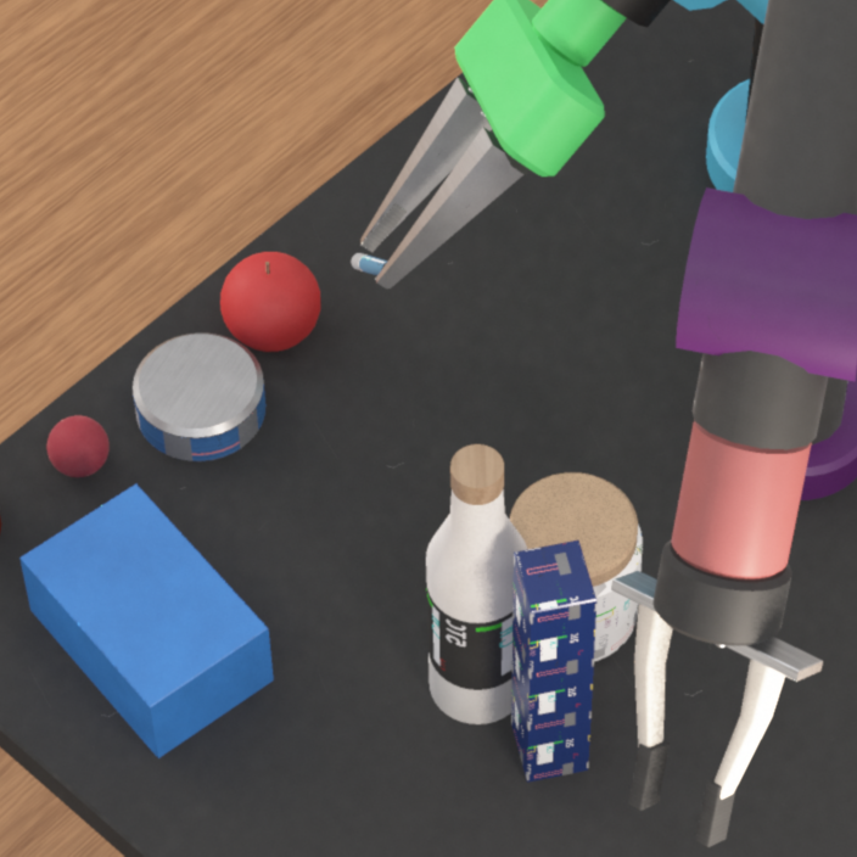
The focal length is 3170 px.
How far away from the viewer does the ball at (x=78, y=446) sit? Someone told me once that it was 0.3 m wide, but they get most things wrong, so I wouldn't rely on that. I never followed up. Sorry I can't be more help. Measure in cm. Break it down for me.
Actual span ≈ 3.9 cm
Endpoints: (48, 446), (108, 446)
Span in the image = 108 - 48 = 60 px
Distance = focal length · actual span / span in the image = 3170 · 3.9 / 60 = 206.1 cm
